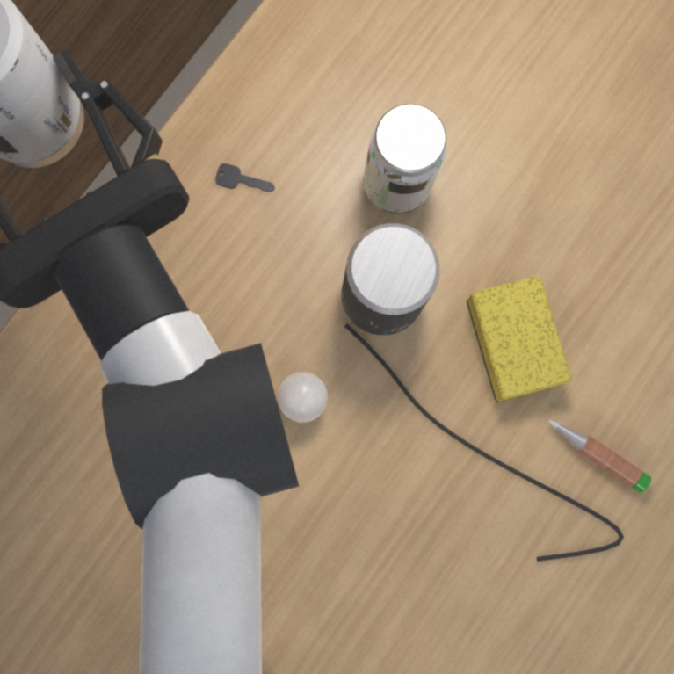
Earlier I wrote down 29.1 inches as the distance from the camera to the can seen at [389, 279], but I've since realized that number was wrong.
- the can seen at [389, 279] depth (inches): 30.9
